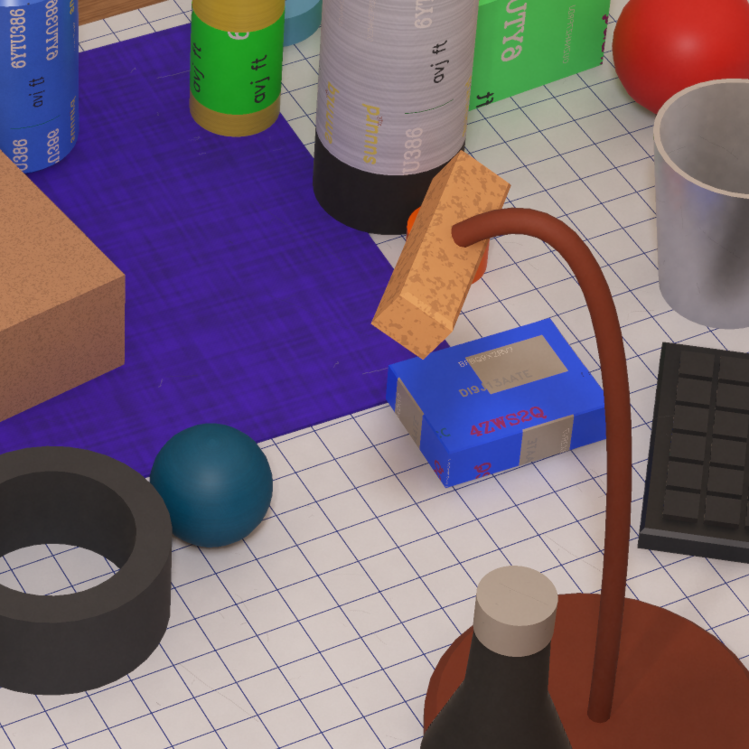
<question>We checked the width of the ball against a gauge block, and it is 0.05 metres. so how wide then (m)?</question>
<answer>0.05 metres.</answer>
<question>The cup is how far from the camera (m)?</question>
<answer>About 1.66 metres.</answer>
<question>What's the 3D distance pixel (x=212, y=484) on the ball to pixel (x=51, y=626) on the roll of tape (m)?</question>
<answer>About 0.11 metres.</answer>
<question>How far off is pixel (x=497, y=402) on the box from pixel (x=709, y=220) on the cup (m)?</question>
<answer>About 0.13 metres.</answer>
